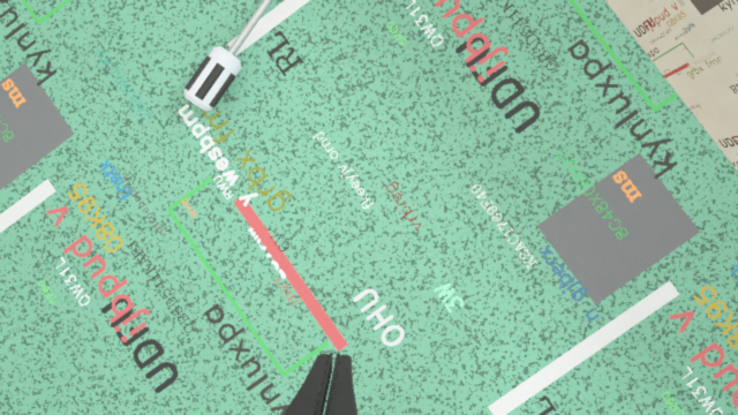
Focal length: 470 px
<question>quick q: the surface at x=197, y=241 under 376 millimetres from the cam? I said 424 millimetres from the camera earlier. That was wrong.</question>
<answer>yes</answer>
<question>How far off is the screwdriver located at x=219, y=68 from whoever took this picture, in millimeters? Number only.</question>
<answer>305</answer>
